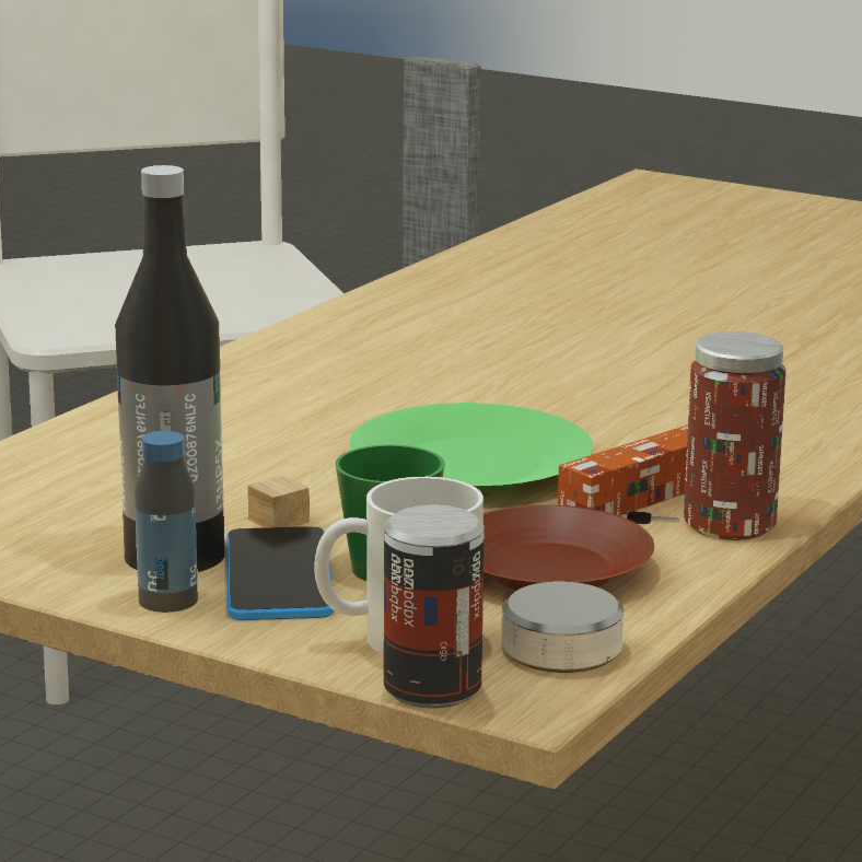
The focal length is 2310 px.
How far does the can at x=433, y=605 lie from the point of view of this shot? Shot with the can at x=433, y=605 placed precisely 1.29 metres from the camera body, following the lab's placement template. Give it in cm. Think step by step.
Distance ≈ 129.0 cm (as stated)
So the depth is 129.0 cm.
